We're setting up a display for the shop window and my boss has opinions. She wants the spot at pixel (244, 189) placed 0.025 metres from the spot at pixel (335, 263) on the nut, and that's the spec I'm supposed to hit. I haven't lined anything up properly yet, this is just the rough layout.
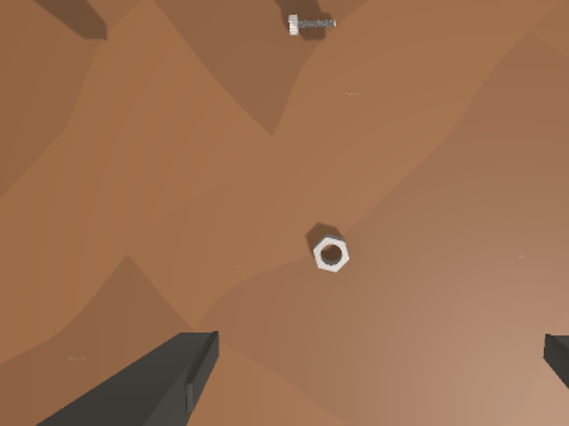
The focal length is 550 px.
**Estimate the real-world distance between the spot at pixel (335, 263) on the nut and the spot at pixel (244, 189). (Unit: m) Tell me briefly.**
Around 0.047 metres.

